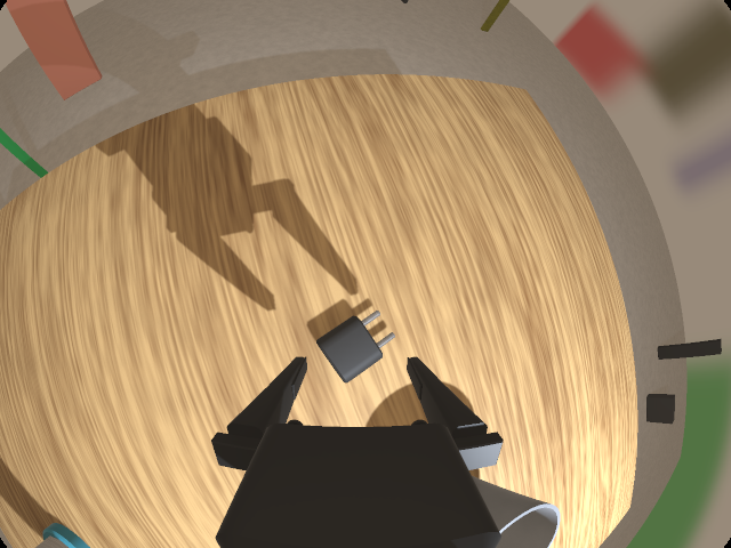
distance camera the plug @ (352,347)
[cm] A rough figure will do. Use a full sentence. Measured from the camera, the plug @ (352,347) is 18 centimetres away.
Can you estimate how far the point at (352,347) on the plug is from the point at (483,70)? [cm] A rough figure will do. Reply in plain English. Straight-line distance, the point at (352,347) on the plug to the point at (483,70): 250 centimetres.
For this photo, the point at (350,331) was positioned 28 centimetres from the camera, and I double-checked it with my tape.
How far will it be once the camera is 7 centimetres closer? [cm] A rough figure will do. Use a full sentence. That comes to 21 centimetres.
